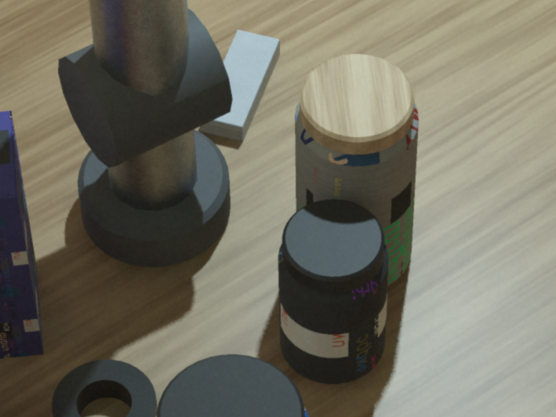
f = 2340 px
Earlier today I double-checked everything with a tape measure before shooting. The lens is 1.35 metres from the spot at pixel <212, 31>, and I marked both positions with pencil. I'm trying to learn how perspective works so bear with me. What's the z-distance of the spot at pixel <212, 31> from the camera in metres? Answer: 1.35 metres
